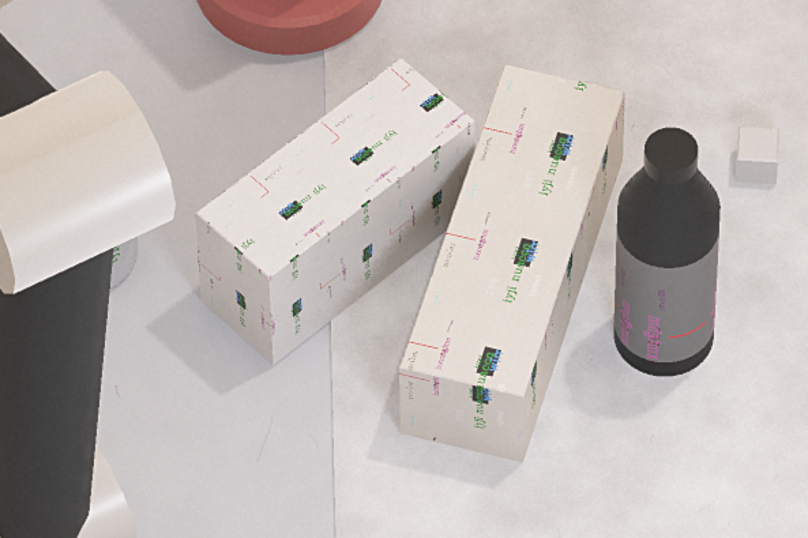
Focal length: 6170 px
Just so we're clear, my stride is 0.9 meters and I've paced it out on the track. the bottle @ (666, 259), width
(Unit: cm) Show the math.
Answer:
Distance ≈ 345.6 cm
Opposite edges: (617, 249), (717, 254)
Size in the image = √((717 - 617)² + (254 - 249)²) = 100 px
True size = distance × size in the image / focal length = 345.6 × 100 / 6170 = 5.6 cm
